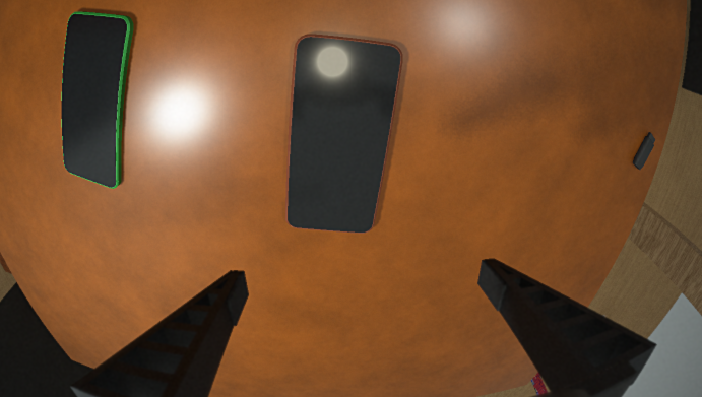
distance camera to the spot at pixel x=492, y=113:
0.223 m
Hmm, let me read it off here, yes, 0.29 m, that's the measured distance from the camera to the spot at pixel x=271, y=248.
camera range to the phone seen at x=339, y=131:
0.23 m
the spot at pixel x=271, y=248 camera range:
0.29 m
